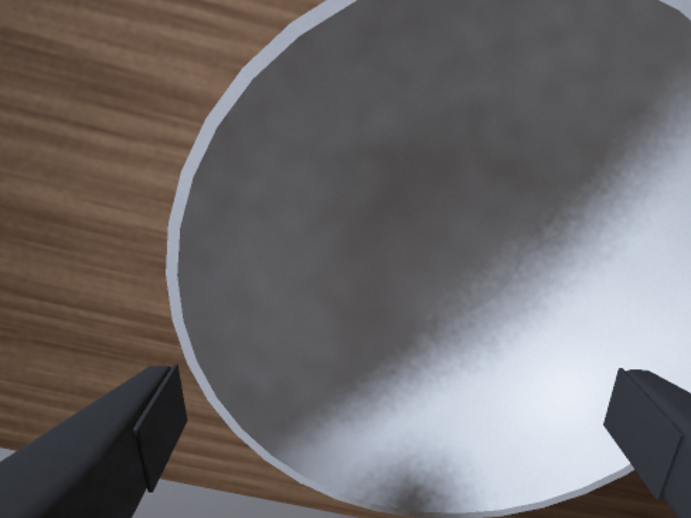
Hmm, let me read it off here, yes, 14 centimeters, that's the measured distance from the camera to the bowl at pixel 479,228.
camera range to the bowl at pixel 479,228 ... 14 centimeters
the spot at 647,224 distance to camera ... 12.2 centimeters
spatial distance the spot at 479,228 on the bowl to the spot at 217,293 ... 7.9 centimeters
